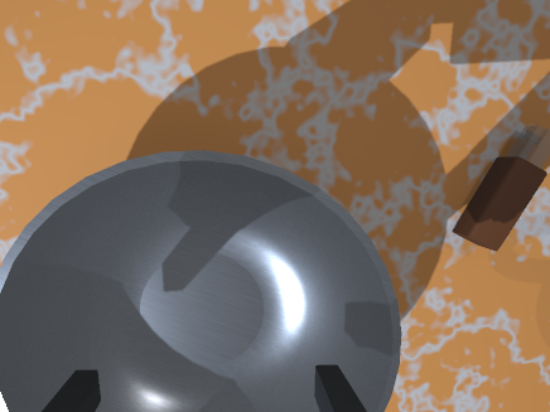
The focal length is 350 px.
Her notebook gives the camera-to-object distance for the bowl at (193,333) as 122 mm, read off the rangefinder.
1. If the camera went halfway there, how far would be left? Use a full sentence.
That comes to 61 mm.
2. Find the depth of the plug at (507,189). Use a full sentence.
Relative to the camera, the plug at (507,189) sits at a depth of 127 mm.
